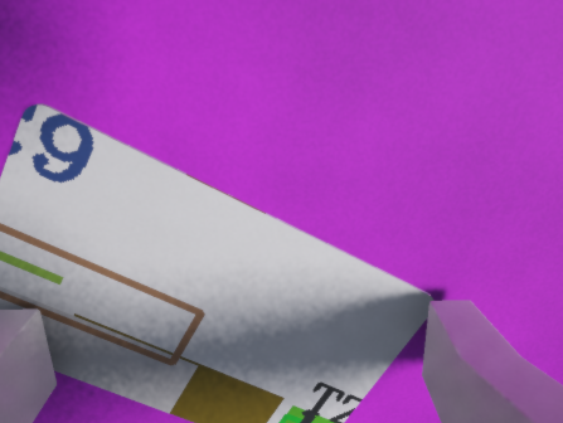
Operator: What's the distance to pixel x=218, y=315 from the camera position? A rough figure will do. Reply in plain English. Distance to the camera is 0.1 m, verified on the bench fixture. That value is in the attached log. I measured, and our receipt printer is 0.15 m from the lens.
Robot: 0.1 m.
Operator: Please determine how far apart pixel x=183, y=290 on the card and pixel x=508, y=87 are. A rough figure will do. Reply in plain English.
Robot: Straight line: 0.07 m.
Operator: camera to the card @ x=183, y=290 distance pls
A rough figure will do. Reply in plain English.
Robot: 0.1 m.
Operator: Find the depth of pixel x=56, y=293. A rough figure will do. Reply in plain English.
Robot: 0.1 m from the camera.
